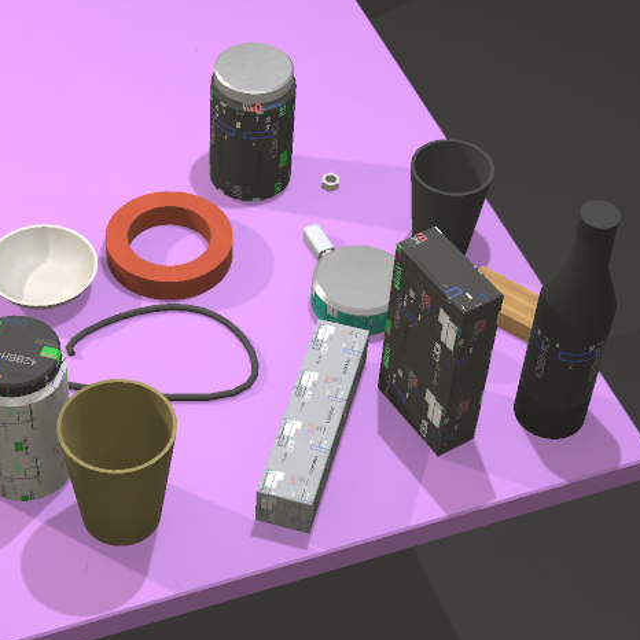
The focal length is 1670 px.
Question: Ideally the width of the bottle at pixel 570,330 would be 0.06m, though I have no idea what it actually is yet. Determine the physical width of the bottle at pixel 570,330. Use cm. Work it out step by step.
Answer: Distance from the camera ≈ 129.2 cm
Opposite edges: (536, 308), (610, 330)
Size in the image = √((610 - 536)² + (330 - 308)²) = 77 px
Actual size = distance from the camera × size in the image / focal length = 129.2 × 77 / 1670 = 6.0 cm
